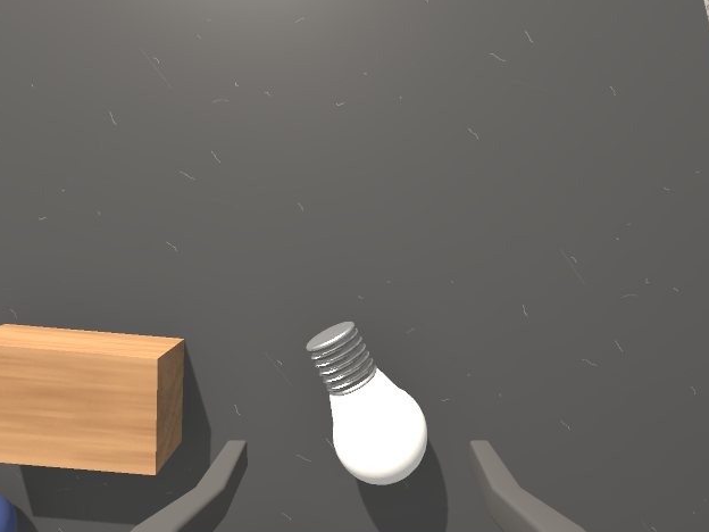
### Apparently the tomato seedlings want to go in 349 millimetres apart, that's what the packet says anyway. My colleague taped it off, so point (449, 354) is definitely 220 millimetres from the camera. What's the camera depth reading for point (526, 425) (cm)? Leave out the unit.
22.5

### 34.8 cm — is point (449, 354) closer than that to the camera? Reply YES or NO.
YES.

